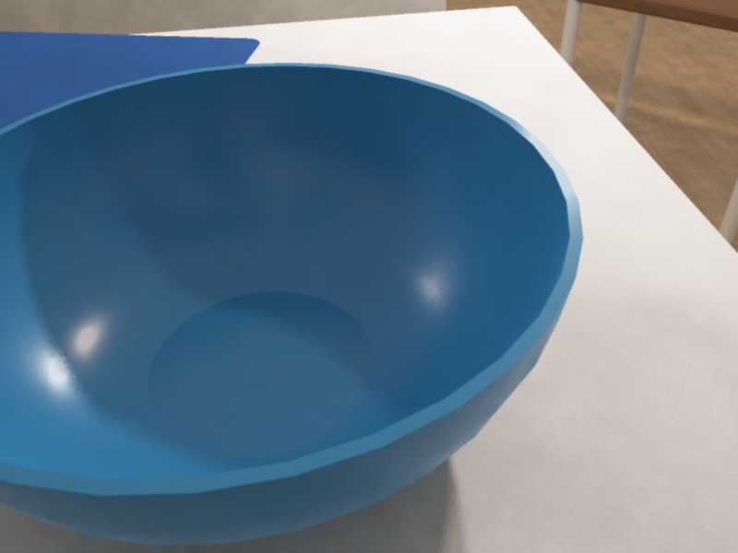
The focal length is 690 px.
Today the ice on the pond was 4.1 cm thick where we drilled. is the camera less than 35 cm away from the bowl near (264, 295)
Yes.
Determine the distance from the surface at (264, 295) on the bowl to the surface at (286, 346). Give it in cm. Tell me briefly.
approx 2.7 cm
